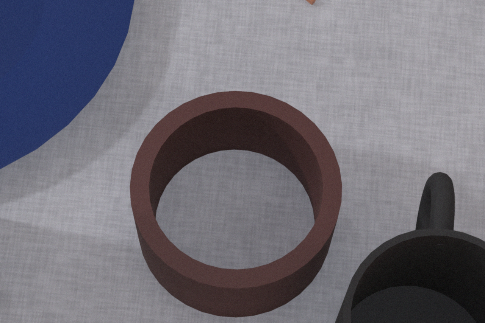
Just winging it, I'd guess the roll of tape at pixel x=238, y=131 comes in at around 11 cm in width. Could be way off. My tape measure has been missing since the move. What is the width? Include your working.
Depth ≈ 47.2 cm
Endpoints: (130, 177), (334, 228)
Apparent size = sqrt((334 - 130)^2 + (228 - 177)^2) = 210 px
Focal length ≈ 1090 px
Actual size = depth * apparent size / focal length = 47.2 * 210 / 1090 = 9.1 cm
